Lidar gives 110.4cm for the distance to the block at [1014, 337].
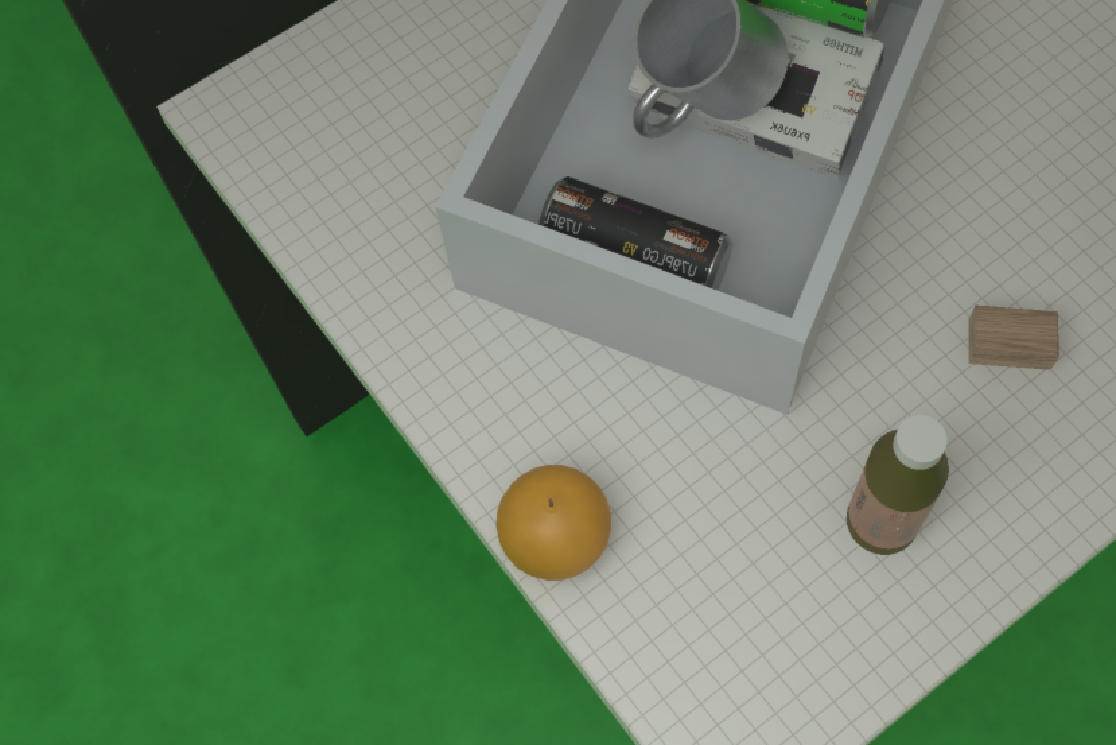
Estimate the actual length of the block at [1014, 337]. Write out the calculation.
Distance ~ 110.4 cm, as given
Edge pixels: (970, 334), (1057, 340)
Size in pixels = sqrt((1057 - 970)**2 + (340 - 334)**2) = 87 px
Focal length ~ 1510 px
Physical size = distance * size in pixels / focal length = 110.4 * 87 / 1510 = 6.4 cm
